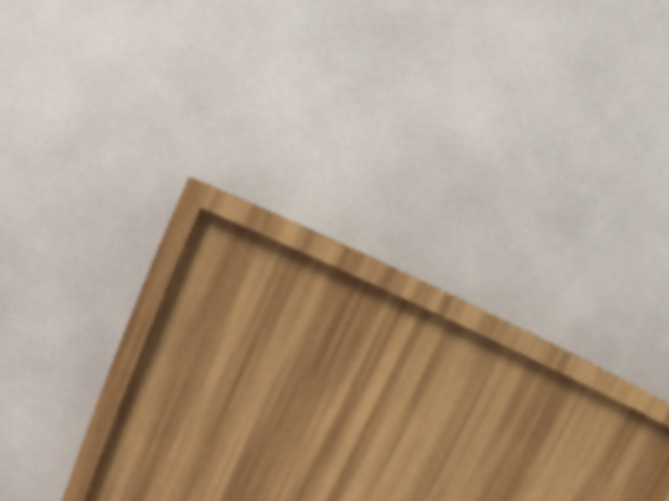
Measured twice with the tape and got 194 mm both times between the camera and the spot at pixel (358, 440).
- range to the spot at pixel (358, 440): 194 mm
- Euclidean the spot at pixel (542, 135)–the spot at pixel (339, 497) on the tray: 120 mm
